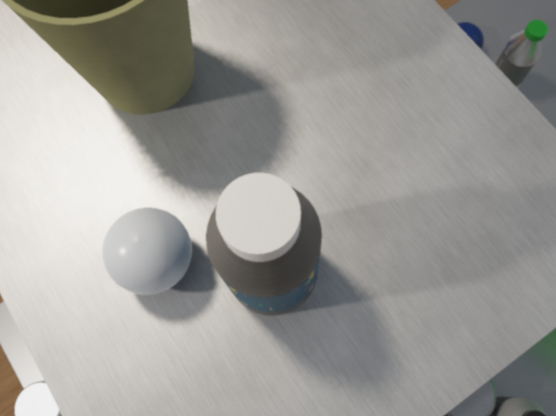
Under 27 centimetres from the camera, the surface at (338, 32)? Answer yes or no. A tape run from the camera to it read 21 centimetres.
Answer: Yes.
